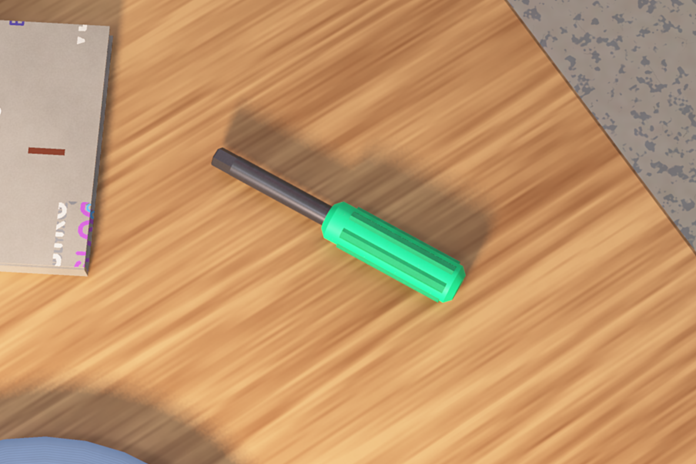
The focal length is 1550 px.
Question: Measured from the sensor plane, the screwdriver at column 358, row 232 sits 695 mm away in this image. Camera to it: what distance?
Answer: 695 mm.

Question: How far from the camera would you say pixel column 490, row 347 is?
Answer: 701 mm.

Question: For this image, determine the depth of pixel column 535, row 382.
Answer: 696 mm.

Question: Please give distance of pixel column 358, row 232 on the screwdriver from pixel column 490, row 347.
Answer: 80 mm.

